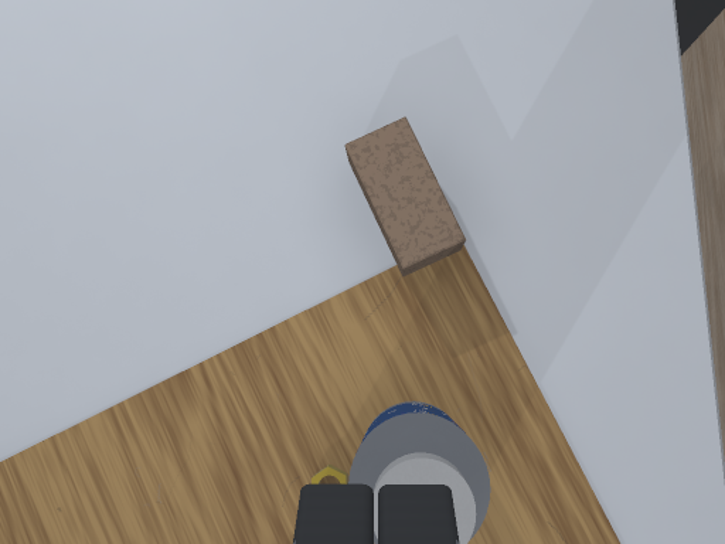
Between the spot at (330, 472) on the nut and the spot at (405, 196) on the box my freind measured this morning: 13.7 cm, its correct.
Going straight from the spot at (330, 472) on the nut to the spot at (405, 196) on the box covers 13.7 cm.
